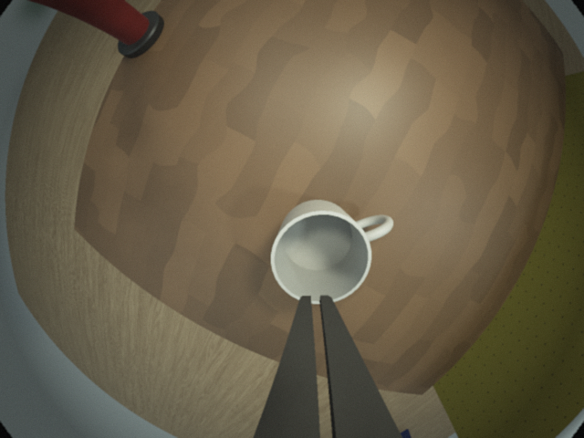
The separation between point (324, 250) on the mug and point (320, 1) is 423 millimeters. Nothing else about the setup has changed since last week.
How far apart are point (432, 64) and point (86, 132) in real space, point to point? It comes to 2515 millimeters.
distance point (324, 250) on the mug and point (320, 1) That's given as 423 millimeters.
